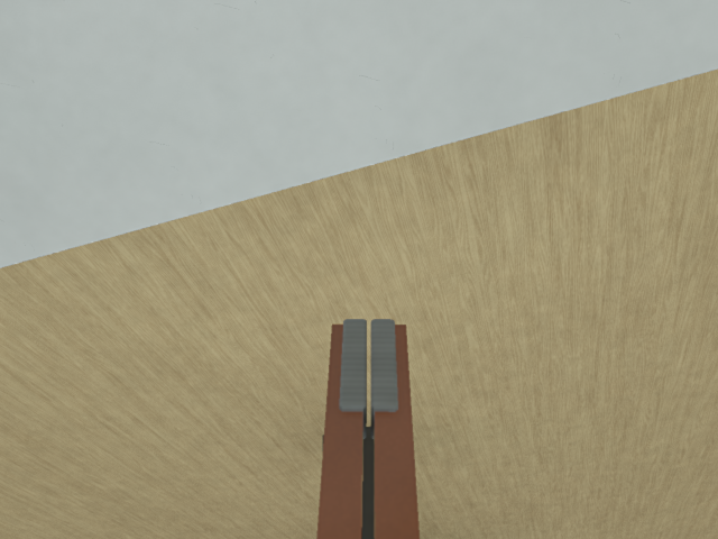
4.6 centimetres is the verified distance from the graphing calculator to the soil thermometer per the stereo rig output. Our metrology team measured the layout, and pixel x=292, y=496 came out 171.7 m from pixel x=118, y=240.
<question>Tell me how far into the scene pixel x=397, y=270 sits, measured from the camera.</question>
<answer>141.7 centimetres</answer>
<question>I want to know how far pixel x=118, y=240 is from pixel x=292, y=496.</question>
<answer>That 171.7 m doesn't fit this picture. I'd estimate 171.7 centimetres.</answer>
